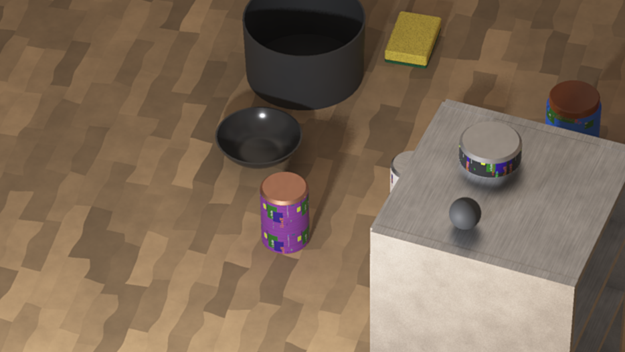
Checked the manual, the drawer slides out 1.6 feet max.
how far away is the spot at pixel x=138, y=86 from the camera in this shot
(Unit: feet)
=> 14.3 feet
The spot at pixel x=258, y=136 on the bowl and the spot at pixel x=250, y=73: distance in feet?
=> 0.4 feet
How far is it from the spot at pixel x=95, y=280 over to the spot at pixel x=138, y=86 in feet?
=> 1.5 feet
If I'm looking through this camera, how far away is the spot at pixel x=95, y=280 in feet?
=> 13.2 feet
